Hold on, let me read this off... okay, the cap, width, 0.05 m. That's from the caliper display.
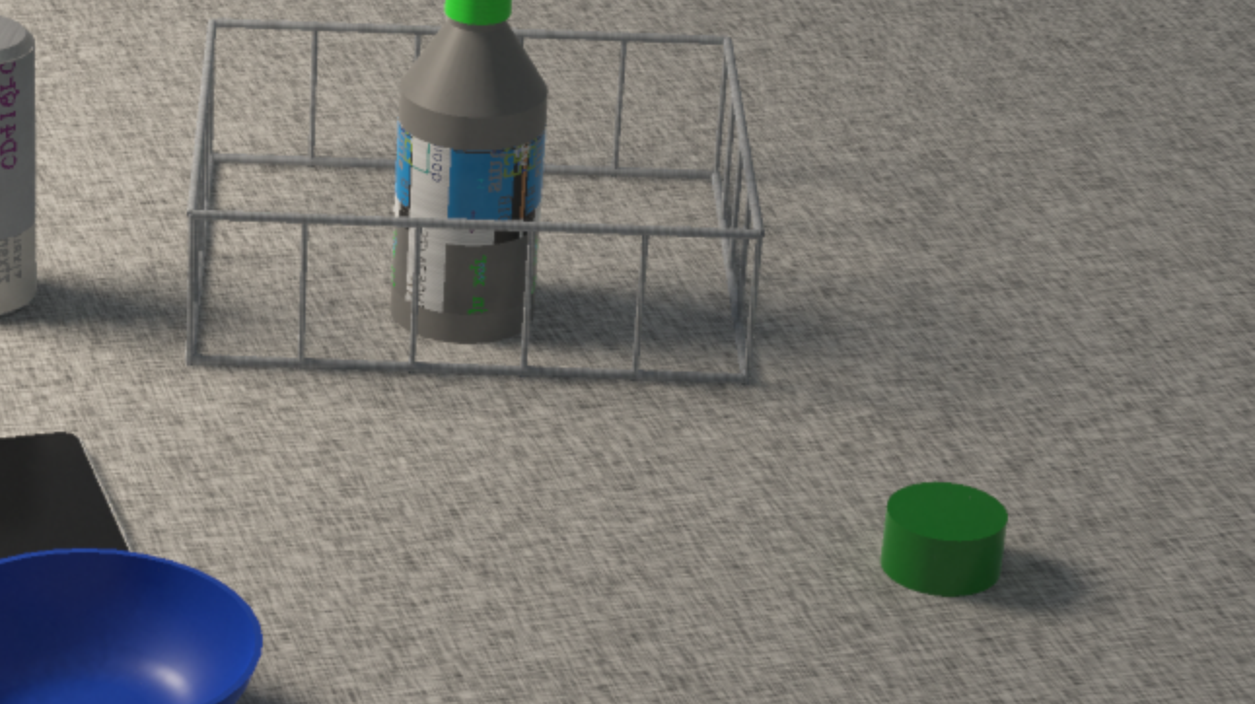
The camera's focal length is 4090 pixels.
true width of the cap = 0.05 m.
